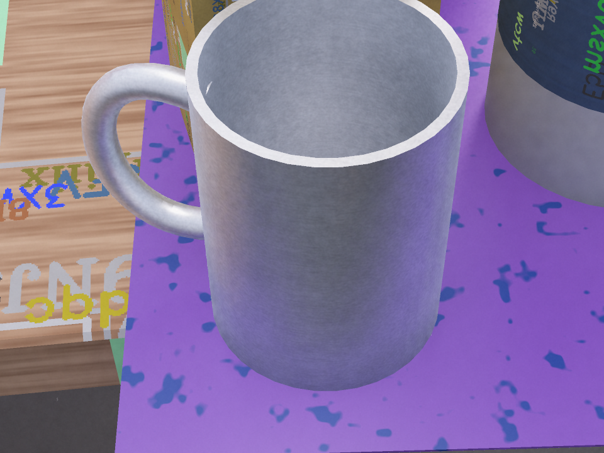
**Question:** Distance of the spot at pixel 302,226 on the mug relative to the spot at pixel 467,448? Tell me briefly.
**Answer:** Roughly 9 cm.

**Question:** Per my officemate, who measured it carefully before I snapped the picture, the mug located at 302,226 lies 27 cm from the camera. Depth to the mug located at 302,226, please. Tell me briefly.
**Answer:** You said it's 27 cm.

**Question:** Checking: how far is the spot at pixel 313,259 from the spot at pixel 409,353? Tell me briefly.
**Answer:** 6 cm

